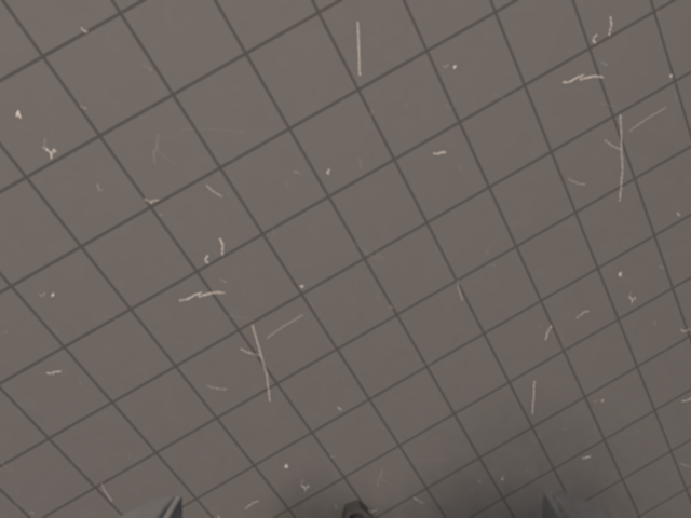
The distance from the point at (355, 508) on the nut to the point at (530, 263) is 16.1 cm.
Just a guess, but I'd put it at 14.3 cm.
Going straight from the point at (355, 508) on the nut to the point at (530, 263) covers 16.1 cm.
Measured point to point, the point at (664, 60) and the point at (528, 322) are 14.2 cm apart.
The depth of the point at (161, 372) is 26.3 cm.
